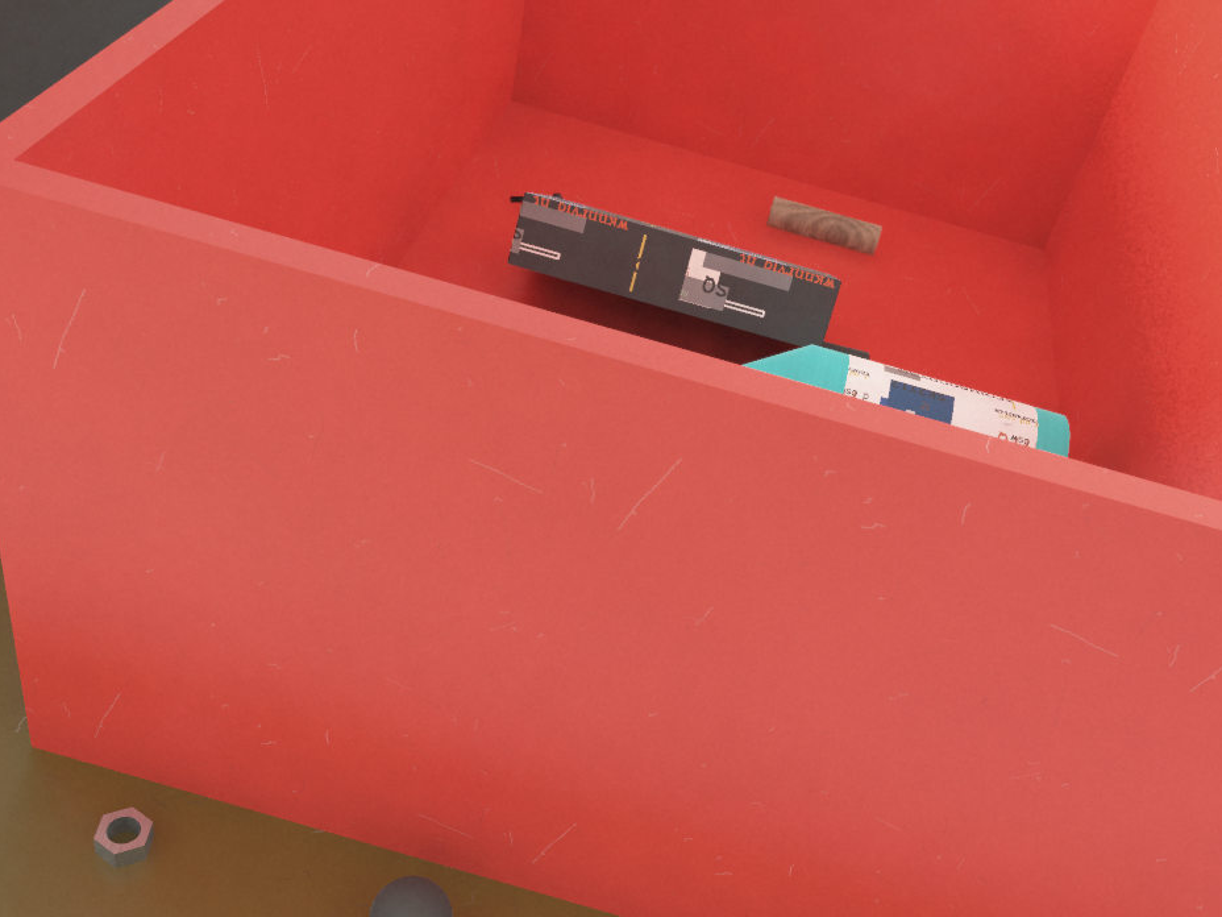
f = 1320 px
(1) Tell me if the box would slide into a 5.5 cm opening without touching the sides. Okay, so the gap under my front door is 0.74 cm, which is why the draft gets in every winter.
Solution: Yep
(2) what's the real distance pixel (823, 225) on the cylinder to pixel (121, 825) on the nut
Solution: 56.3 cm
